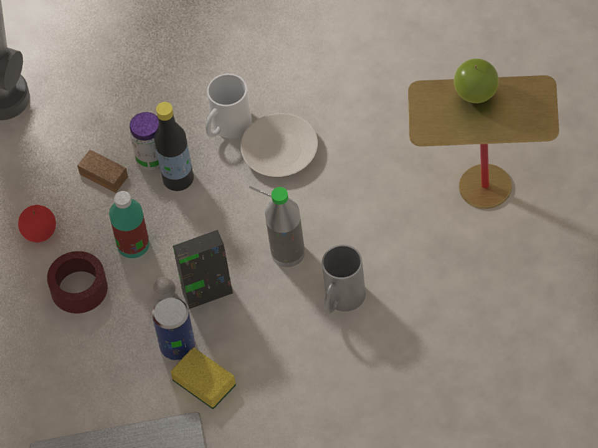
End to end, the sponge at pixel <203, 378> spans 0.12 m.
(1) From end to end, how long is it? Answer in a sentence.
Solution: It's 0.12 m long.
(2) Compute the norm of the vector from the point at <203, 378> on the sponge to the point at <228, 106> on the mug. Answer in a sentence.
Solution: It comes to 0.63 m.
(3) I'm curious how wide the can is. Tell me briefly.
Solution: 0.08 m
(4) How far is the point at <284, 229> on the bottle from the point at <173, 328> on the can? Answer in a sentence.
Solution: I get 0.32 m.
